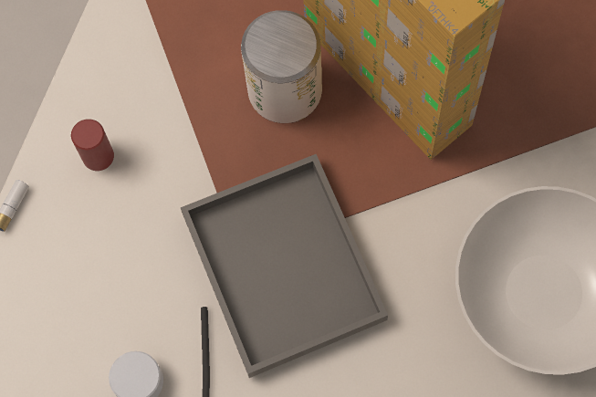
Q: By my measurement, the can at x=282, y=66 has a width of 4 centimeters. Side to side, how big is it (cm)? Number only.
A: 4
